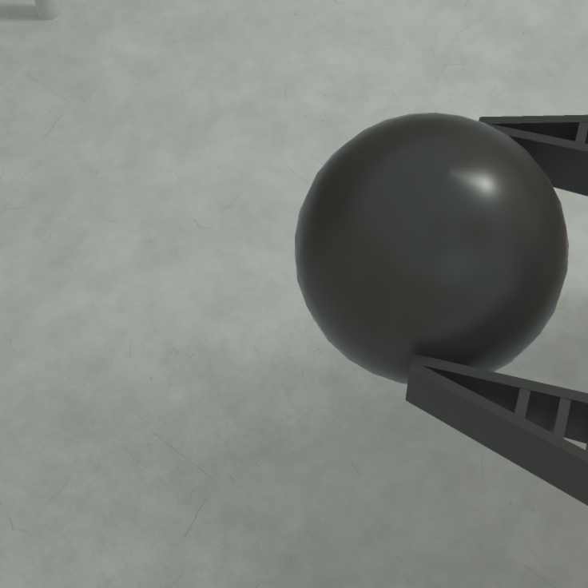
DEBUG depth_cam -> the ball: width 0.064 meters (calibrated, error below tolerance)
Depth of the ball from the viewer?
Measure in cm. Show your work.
Physical size ≈ 6.4 cm (your figure)
Opposite edges: (296, 265), (564, 226)
Size in the image = √((564 - 296)² + (265 - 226)²) = 271 px
Focal length ≈ 1380 px
Depth = focal length × physical size / size in the image = 1380 × 6.4 / 271 = 32.6 cm
